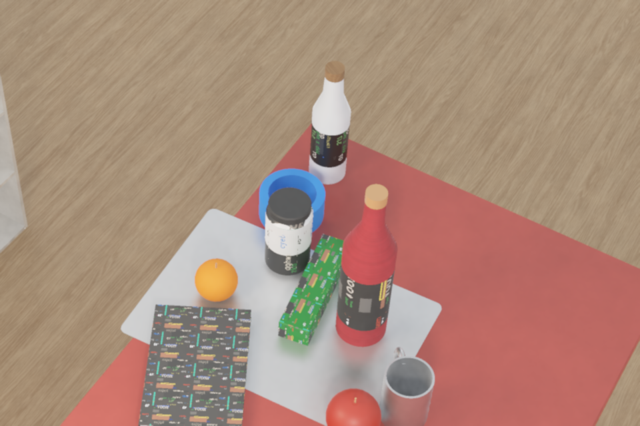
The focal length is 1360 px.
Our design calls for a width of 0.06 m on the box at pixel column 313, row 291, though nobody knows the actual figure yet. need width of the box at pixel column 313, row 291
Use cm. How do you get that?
Distance from the camera ≈ 202.2 cm
Opposite edges: (299, 282), (330, 297)
Apparent size = √((330 - 299)² + (297 - 282)²) = 34 px
Actual size = distance from the camera · apparent size / focal length = 202.2 · 34 / 1360 = 5.1 cm
